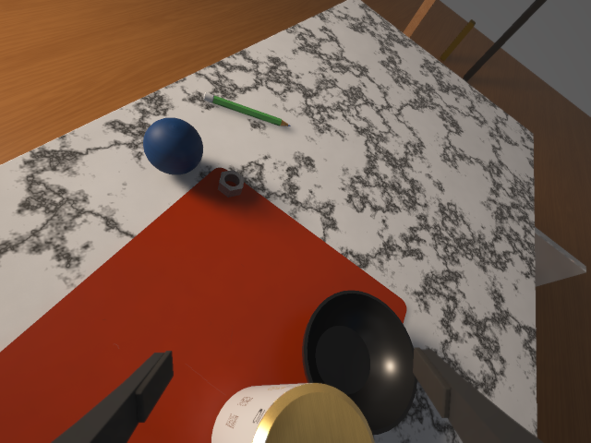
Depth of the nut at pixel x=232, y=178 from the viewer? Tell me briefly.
It's 33 cm away.
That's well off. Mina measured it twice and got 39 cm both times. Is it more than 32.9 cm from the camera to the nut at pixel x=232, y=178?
yes
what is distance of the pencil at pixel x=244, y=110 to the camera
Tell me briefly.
46.2 cm from the camera.
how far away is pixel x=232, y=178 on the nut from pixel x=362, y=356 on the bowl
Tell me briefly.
It comes to 27.7 cm.
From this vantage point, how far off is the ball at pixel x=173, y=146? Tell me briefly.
That's 31.9 cm.
